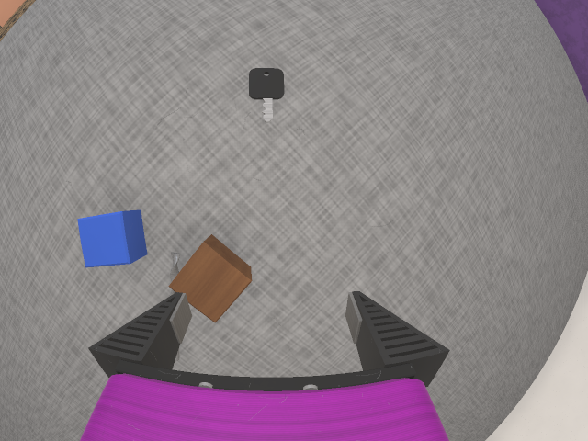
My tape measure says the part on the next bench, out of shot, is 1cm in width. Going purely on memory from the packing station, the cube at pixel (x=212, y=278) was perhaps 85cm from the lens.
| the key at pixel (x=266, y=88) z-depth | 16cm |
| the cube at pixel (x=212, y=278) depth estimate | 13cm |
